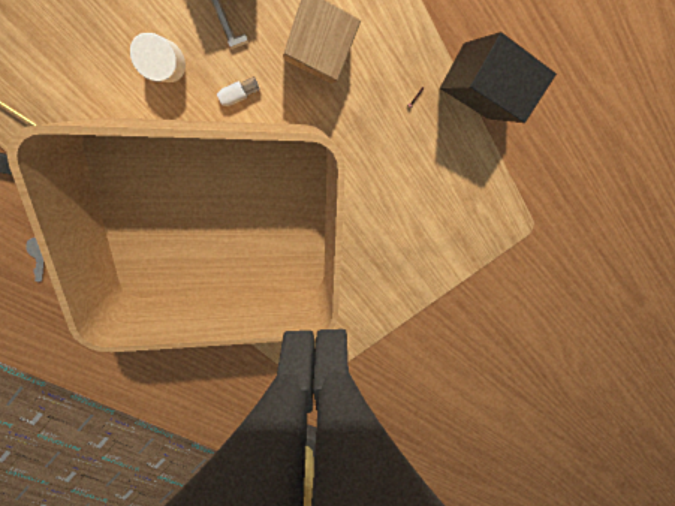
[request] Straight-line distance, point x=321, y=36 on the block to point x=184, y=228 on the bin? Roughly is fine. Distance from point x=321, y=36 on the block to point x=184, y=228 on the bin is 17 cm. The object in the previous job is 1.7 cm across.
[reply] 17 cm
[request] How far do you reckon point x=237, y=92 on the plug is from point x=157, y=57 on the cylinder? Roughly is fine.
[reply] around 5 cm
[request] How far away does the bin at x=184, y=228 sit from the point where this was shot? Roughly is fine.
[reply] around 27 cm
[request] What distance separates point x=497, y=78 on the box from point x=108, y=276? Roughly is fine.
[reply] around 31 cm
